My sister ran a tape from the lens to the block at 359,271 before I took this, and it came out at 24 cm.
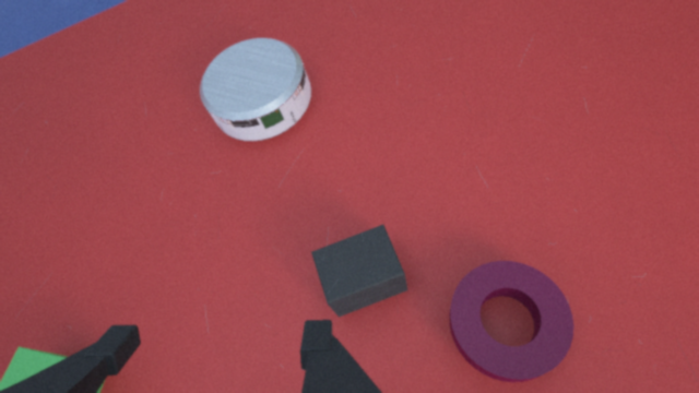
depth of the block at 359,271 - 24 cm
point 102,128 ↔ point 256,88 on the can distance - 16 cm
